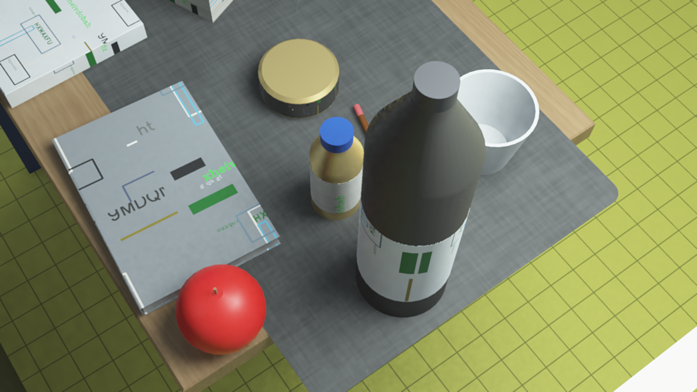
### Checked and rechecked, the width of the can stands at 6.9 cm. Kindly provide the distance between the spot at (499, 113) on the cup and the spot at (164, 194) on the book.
29.2 cm

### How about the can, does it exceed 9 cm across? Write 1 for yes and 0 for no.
0

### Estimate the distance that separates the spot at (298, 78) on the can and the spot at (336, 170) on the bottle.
It comes to 13.4 cm.

